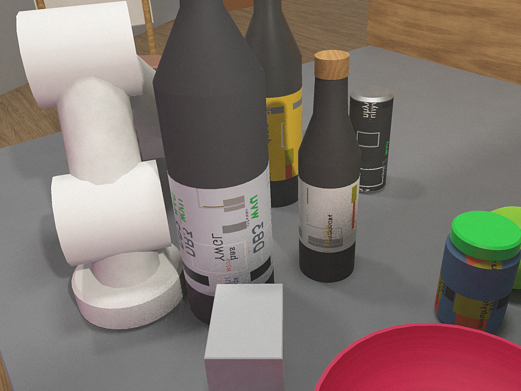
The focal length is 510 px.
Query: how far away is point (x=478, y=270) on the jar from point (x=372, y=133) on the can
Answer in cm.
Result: Approximately 25.4 cm.
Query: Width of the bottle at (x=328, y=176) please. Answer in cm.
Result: About 5.7 cm across.
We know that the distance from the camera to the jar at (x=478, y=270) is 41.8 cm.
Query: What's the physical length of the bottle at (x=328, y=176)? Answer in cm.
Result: 23.5 cm.
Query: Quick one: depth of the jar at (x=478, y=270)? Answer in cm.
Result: I'll go with the given 41.8 cm.
